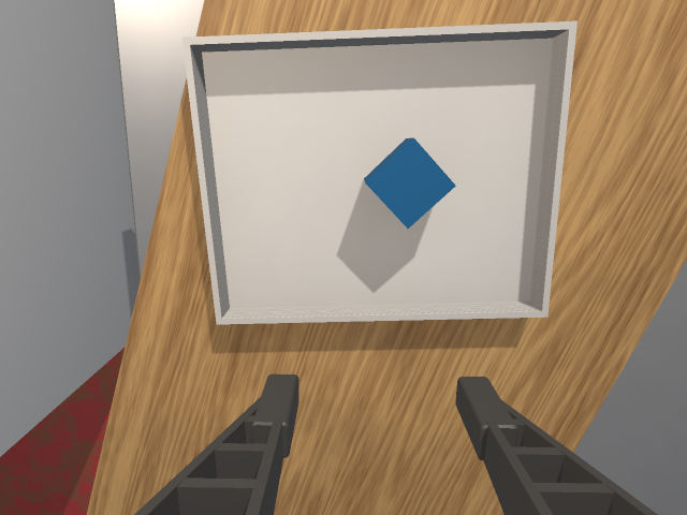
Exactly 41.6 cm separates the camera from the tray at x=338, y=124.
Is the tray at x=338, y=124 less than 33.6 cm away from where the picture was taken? no
